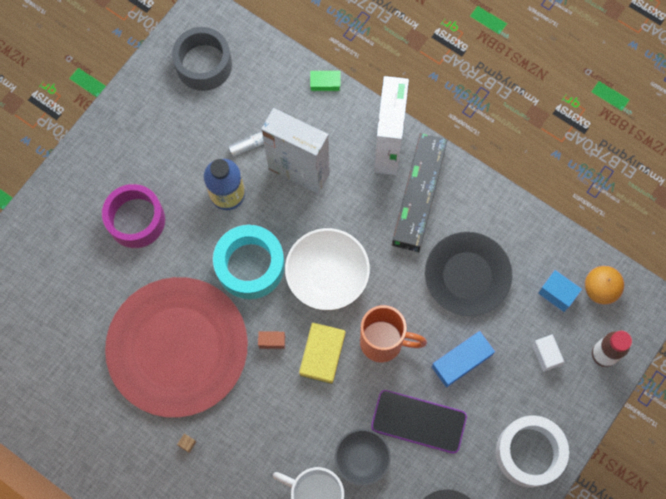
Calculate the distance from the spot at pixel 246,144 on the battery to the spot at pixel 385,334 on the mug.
Around 0.4 meters.
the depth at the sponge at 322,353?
Around 1.75 meters.
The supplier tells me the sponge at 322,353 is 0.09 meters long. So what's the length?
0.09 meters.
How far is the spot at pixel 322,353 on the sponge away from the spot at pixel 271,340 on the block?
Around 0.09 meters.
